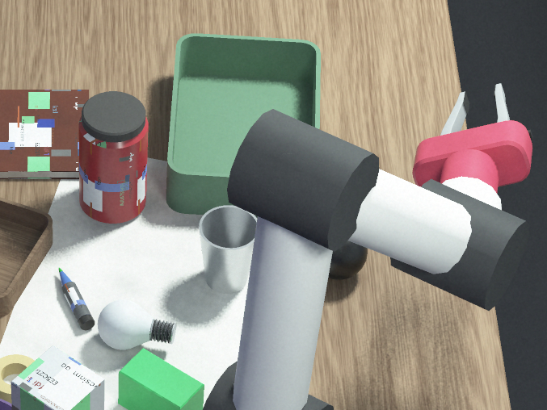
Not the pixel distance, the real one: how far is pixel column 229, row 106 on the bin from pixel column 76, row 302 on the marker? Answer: ~1.3 feet
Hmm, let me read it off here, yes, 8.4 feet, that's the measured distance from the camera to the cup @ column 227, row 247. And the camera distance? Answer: 8.4 feet
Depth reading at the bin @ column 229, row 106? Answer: ~9 feet
